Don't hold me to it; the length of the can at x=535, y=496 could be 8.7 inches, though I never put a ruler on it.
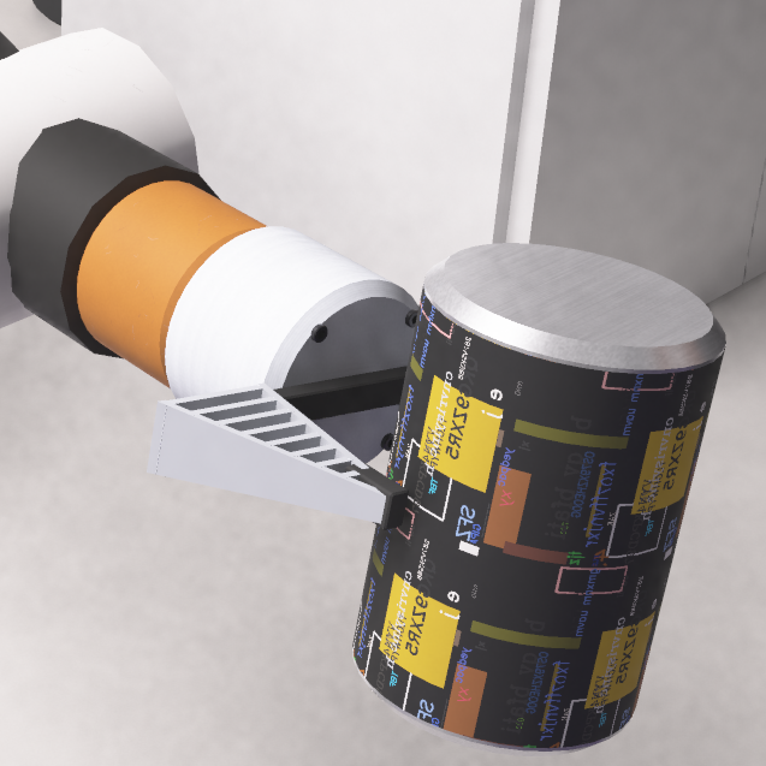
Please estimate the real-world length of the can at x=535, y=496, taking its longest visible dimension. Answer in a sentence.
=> The span of the can at x=535, y=496 along its longest direction is 5 inches.
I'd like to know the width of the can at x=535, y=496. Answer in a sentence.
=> The true width of the can at x=535, y=496 is 2.8 inches.
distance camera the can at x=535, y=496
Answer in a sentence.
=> The can at x=535, y=496 has a depth from the camera of 21.9 inches.
